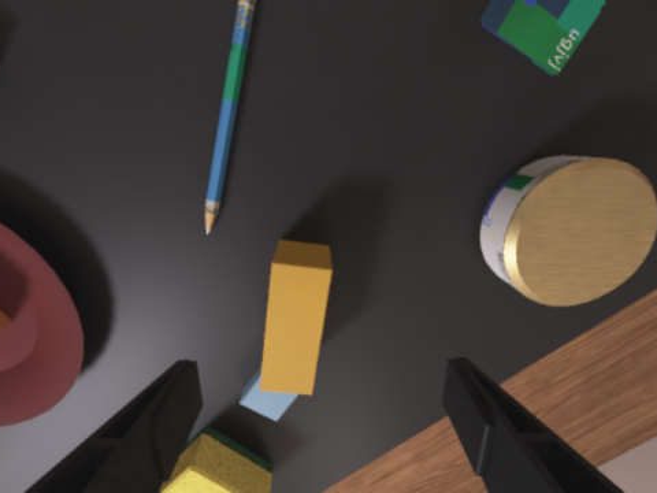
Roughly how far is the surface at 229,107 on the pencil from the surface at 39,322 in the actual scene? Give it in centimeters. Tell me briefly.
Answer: Close to 18.7 cm.
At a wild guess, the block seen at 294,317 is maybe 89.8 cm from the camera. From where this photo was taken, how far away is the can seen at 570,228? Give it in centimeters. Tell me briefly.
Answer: Roughly 16.7 cm.
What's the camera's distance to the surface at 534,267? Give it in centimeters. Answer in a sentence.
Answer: It's roughly 17.3 cm from the lens.
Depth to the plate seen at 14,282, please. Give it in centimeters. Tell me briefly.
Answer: Approximately 19.6 cm.
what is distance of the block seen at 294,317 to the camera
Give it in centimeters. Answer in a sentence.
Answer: The depth is 17.2 cm.
